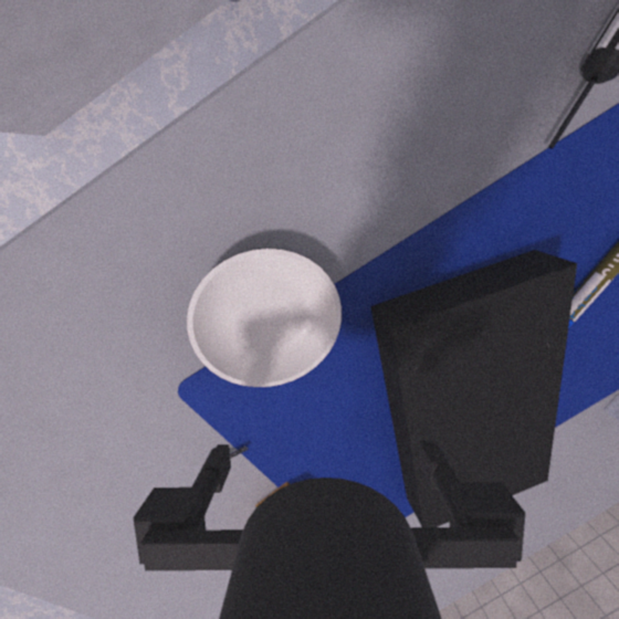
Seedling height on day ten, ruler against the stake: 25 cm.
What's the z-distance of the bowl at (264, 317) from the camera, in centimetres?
21.3
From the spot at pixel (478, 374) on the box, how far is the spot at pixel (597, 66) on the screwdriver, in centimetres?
19
